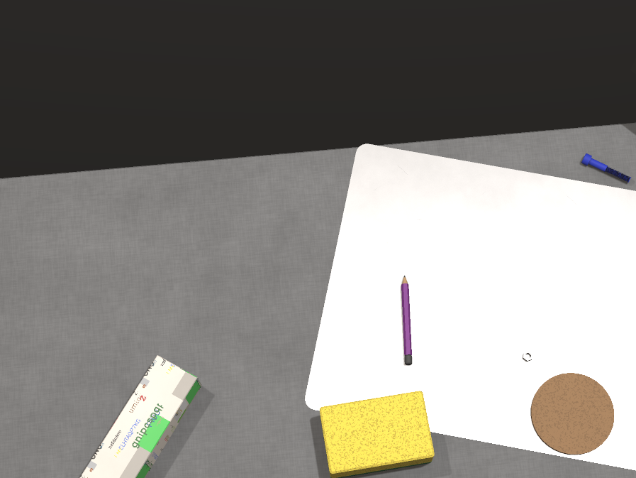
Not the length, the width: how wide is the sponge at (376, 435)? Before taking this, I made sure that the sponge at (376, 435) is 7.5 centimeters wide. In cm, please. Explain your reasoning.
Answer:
Actual size = 7.5 cm (your figure)
Answer: 7.5 cm
